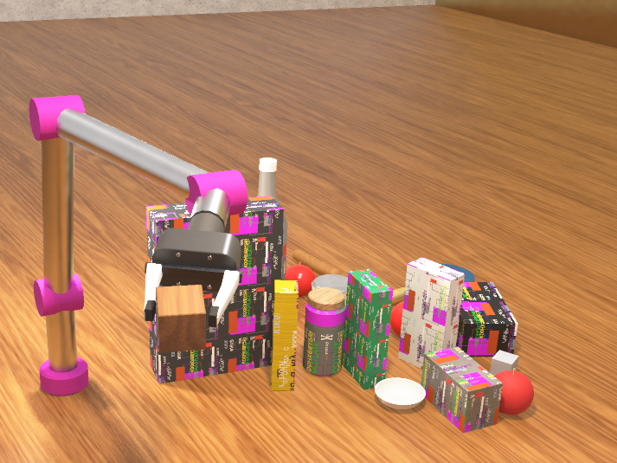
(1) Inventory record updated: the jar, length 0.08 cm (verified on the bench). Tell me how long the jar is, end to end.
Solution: About 14.6 cm, going by the photo. Is 0.08 cm a typo?
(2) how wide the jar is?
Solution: 6.3 cm
